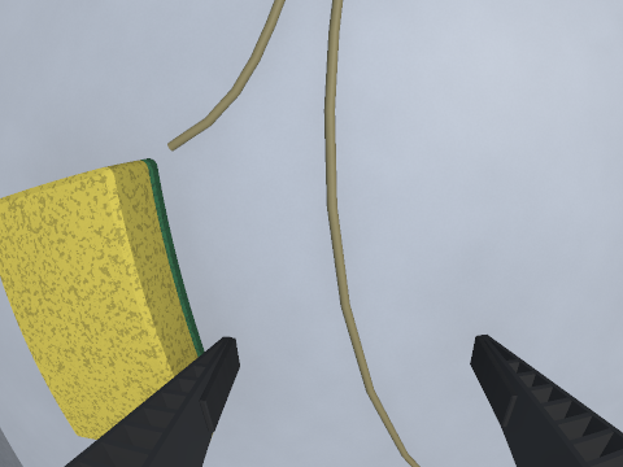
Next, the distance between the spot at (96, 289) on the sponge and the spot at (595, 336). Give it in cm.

20.5

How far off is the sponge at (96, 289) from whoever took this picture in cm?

9.9

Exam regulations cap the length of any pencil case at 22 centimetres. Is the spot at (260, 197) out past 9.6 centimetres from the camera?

Yep

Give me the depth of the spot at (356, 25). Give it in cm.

10.1

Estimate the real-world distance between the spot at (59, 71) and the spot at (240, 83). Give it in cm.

8.1

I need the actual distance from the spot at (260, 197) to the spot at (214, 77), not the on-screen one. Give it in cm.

4.4

